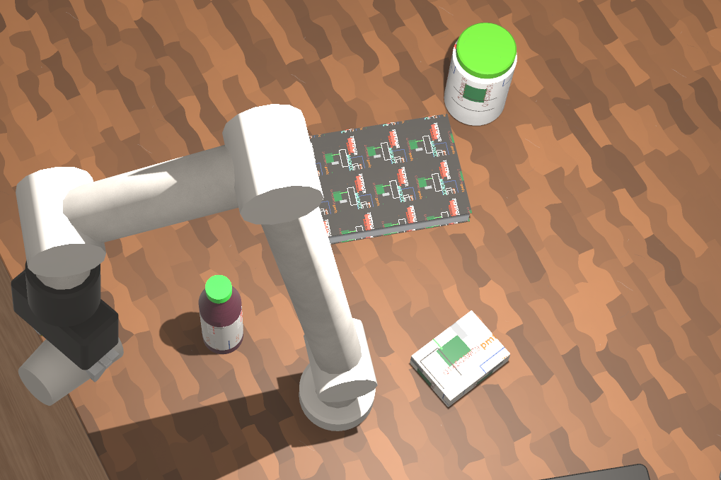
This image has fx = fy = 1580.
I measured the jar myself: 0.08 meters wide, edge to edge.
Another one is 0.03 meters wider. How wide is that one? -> 0.11 meters.
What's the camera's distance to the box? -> 1.97 meters.
